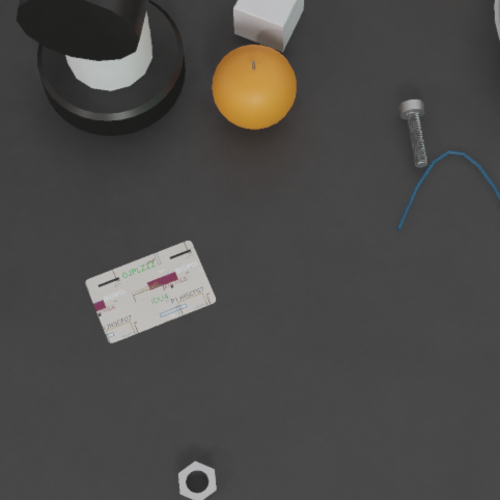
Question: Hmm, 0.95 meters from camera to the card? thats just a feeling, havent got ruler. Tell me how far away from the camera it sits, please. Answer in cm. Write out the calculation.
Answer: Actual size ≈ 5.3 cm
Endpoints: (138, 259), (163, 323)
Size in pixels = √((163 − 138)² + (323 − 259)²) = 69 px
Focal length ≈ 1450 px
Depth = focal length × actual size ÷ size in pixels = 1450 × 5.3 ÷ 69 = 111.4 cm
